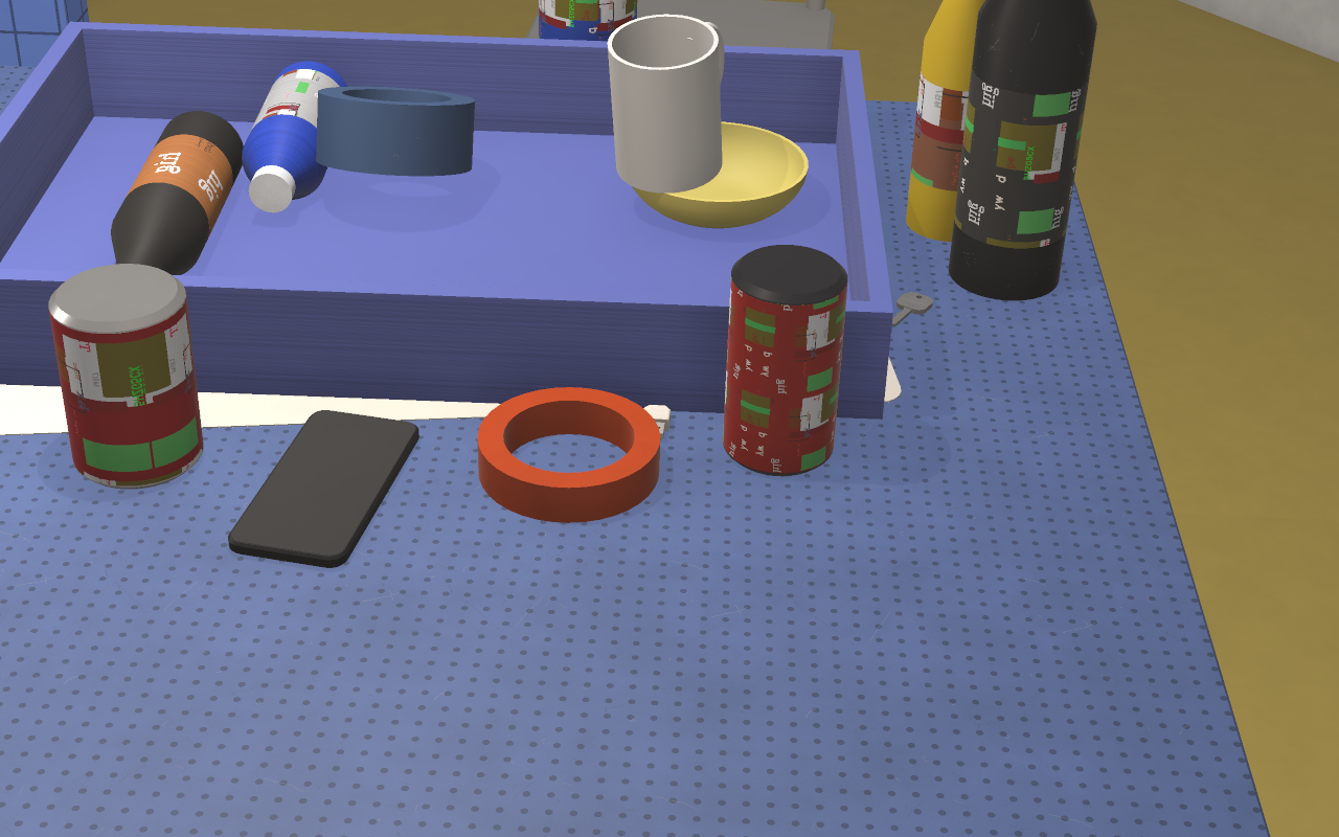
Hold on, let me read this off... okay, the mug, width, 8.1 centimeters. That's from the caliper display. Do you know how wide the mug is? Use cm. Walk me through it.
Physical span ≈ 8.1 cm (your figure)
Answer: 8.1 cm
